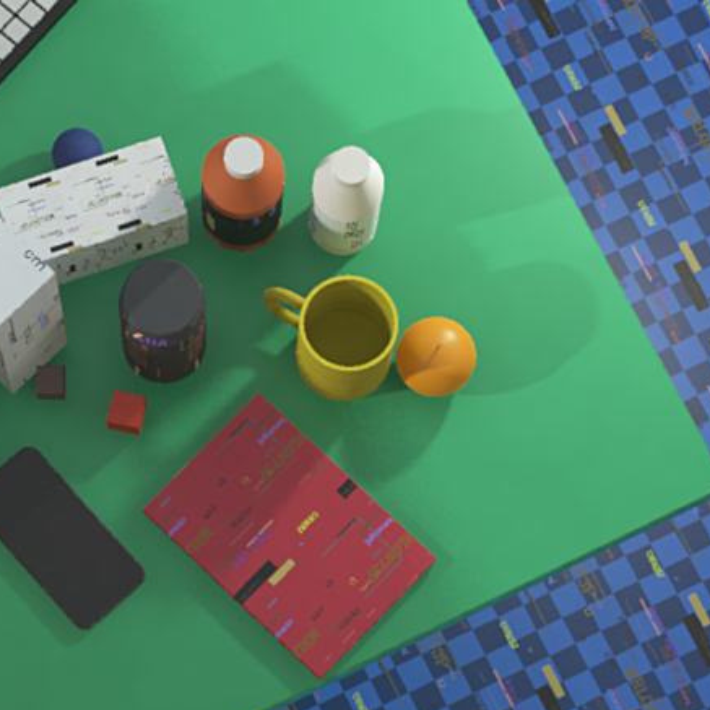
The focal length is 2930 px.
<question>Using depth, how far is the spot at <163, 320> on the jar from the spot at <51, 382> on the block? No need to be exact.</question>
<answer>15cm</answer>
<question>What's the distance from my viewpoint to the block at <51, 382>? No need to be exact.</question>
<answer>237cm</answer>
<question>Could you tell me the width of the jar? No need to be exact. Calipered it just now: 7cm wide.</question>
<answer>7cm</answer>
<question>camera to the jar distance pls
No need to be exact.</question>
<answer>236cm</answer>
